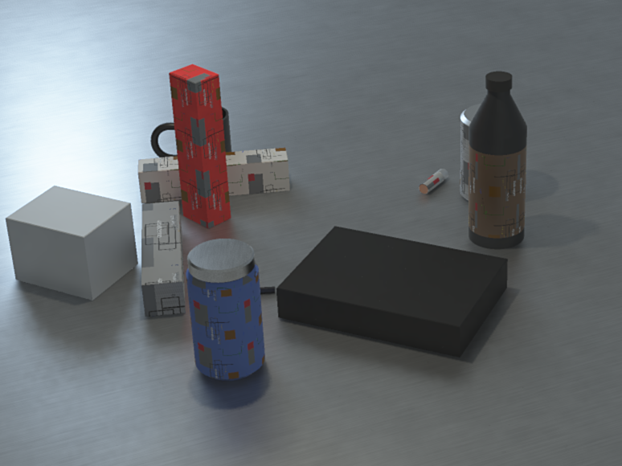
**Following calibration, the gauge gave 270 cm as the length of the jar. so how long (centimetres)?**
It looks closer to 14 cm, so I'd double-check that 270 cm.

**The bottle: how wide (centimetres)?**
6 cm.

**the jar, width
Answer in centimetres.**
7 cm.

